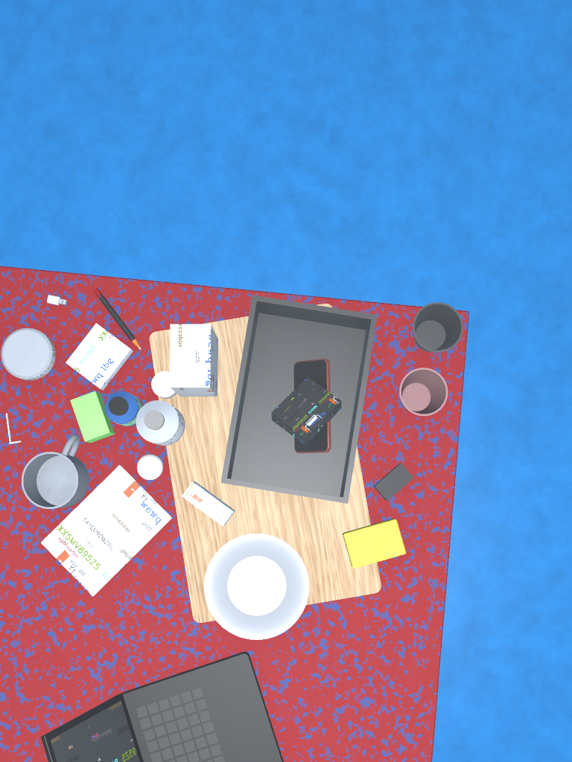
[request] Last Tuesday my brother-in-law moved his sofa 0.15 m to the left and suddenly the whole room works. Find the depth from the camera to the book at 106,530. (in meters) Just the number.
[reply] 1.78
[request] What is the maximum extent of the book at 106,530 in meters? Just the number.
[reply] 0.18
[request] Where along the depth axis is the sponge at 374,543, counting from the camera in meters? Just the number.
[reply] 1.75
